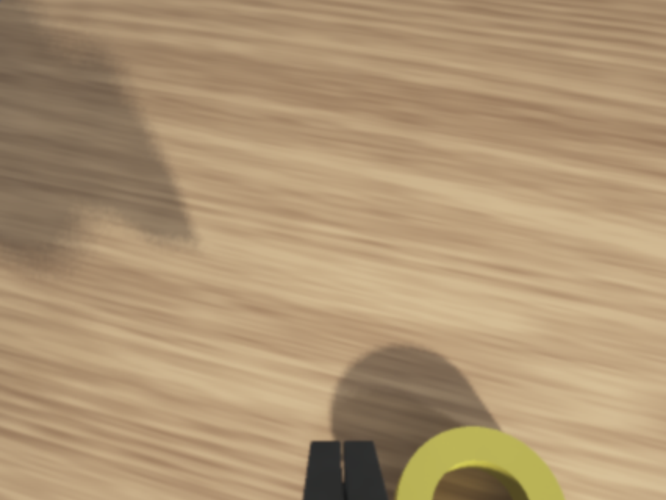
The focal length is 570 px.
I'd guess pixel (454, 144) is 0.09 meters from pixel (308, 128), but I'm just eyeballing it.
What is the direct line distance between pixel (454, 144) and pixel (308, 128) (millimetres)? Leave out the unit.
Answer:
70
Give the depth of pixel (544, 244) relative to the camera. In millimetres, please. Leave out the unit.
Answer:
245
